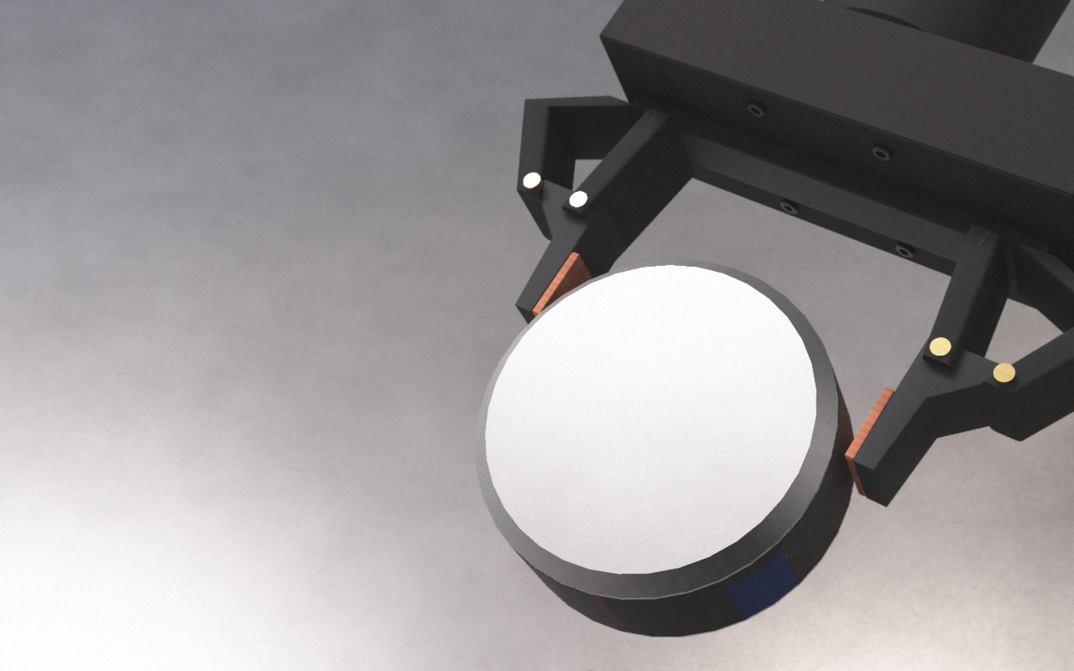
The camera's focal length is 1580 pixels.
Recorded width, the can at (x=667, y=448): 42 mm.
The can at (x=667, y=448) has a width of 42 mm.
